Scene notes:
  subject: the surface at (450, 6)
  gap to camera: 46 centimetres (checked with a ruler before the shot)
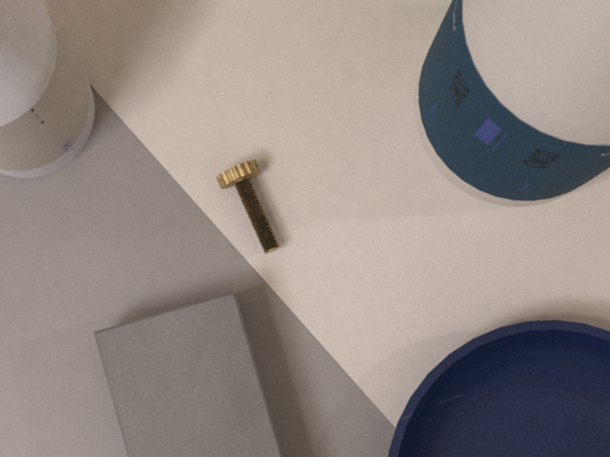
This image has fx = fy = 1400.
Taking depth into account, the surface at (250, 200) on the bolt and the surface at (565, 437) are 15 centimetres apart.
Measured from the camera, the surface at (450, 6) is 46 centimetres away.
